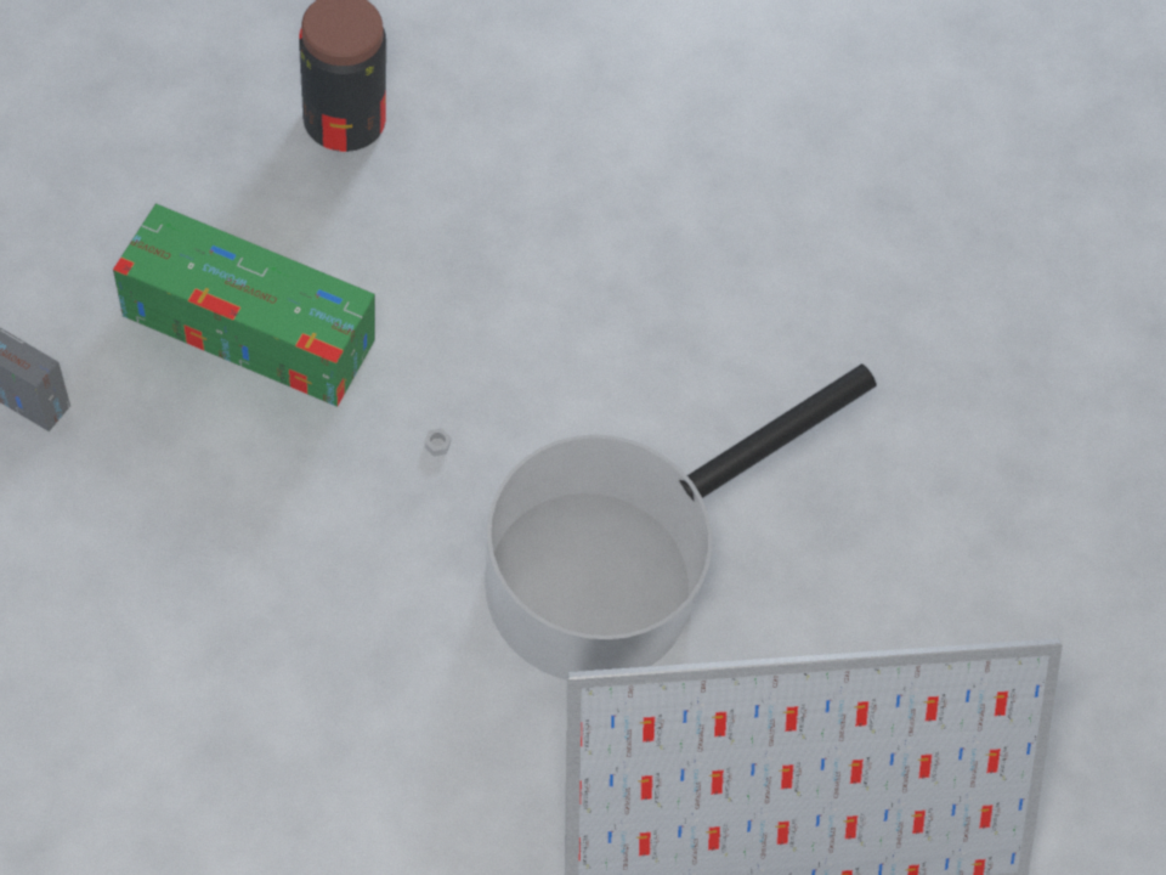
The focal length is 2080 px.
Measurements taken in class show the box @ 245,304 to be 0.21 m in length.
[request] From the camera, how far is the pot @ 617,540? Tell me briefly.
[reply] The camera is separated from the pot @ 617,540 by 1.67 m.
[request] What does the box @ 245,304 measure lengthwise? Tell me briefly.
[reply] The span of the box @ 245,304 along its longest direction is 0.21 m.
